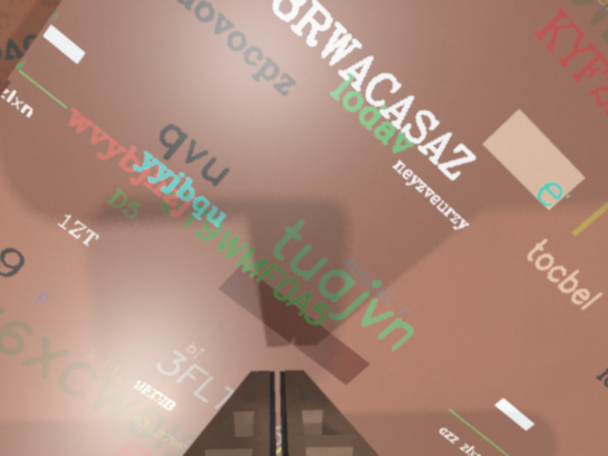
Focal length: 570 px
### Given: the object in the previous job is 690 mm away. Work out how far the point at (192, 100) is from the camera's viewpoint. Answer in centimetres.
Around 10.3 centimeters.

